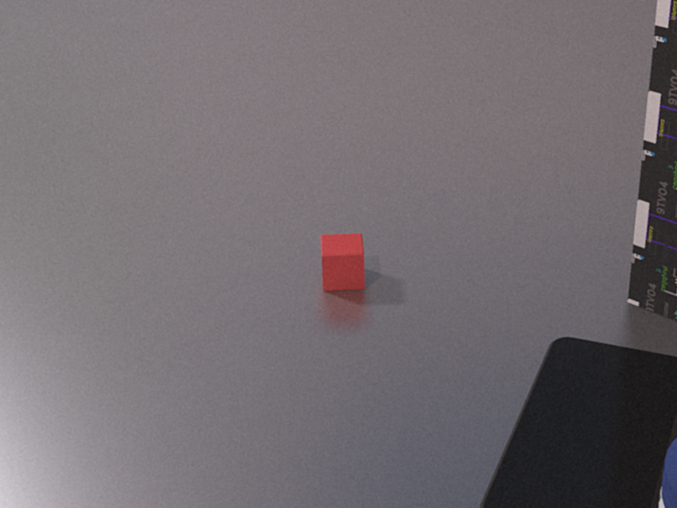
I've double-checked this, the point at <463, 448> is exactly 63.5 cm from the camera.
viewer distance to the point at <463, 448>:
63.5 cm
